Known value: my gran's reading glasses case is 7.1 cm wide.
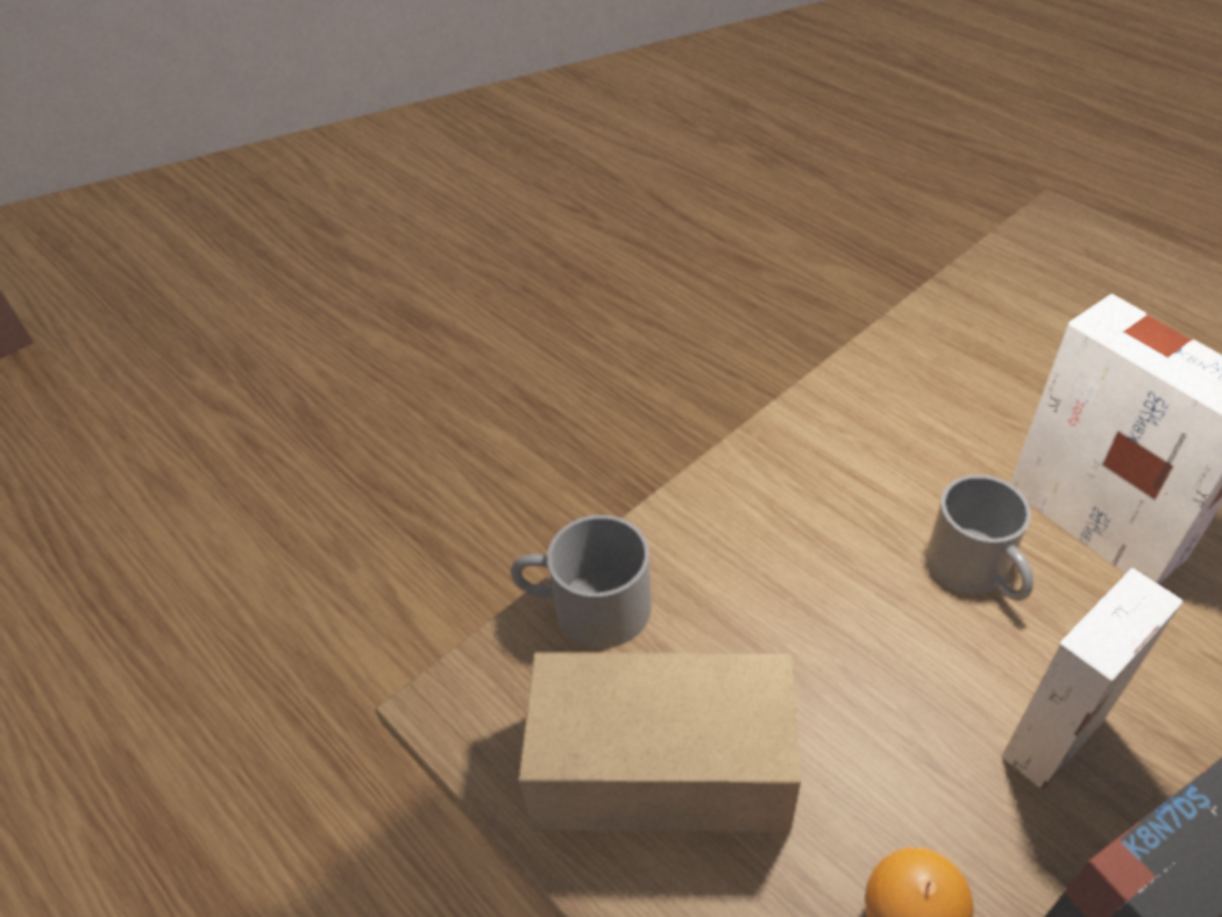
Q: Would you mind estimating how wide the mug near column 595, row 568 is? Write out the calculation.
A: Distance from the camera ~ 85.2 cm
Endpoints: (556, 536), (646, 624)
Apparent size = sqrt((646 - 556)**2 + (624 - 536)**2) = 126 px
Focal length ~ 990 px
Physical size = distance from the camera * apparent size / focal length = 85.2 * 126 / 990 = 10.8 cm
